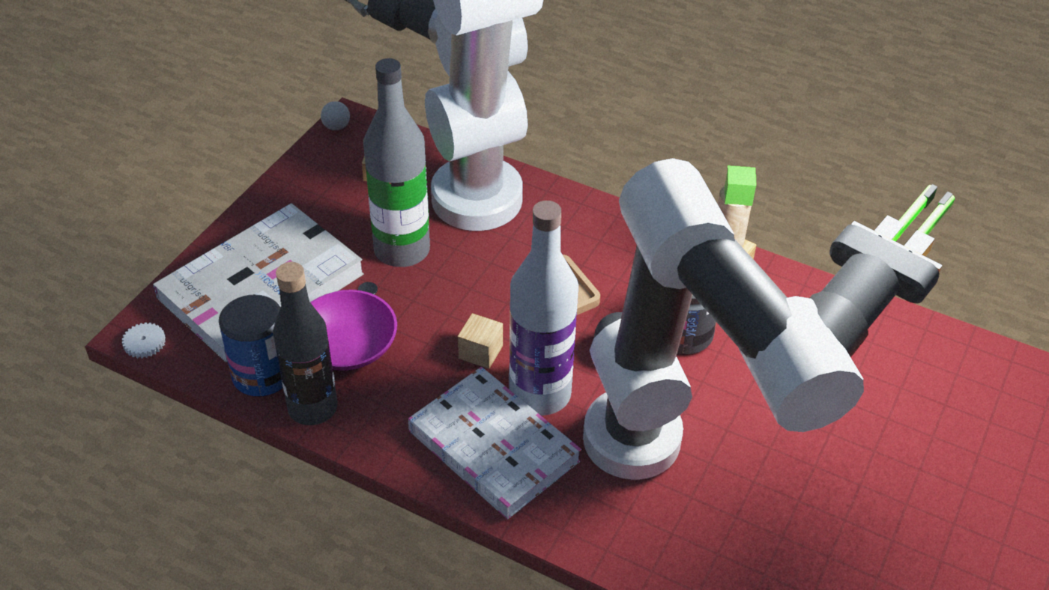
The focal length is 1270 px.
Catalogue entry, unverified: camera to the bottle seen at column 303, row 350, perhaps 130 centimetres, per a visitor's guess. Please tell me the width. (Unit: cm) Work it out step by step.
Depth ≈ 142.4 cm
Edges: (276, 348), (328, 338)
Span in the image = √((328 − 276)² + (348 − 338)²) = 53 px
Real span = depth × span in the image / focal length = 142.4 × 53 / 1270 = 5.9 cm
